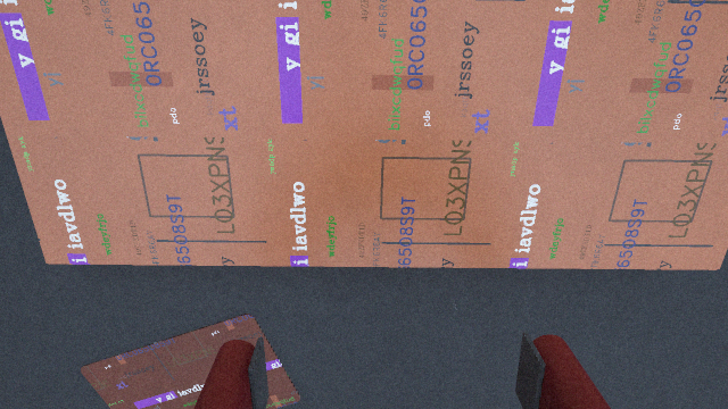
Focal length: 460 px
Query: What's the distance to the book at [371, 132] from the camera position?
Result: 5.6 inches
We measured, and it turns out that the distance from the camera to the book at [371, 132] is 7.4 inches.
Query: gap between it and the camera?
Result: 7.4 inches
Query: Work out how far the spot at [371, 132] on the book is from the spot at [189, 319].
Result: 6.2 inches
